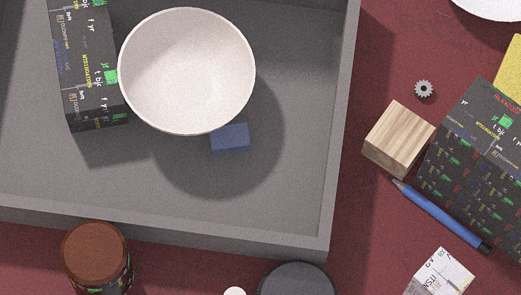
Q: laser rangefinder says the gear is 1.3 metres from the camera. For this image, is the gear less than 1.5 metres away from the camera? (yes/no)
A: yes
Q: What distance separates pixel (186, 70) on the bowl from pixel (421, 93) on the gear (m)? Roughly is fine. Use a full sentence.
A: The straight-line distance between pixel (186, 70) on the bowl and pixel (421, 93) on the gear is 0.2 metres.
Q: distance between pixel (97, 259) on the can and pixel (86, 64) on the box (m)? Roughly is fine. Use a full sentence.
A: Taking depth into account, pixel (97, 259) on the can and pixel (86, 64) on the box are 0.2 metres apart.
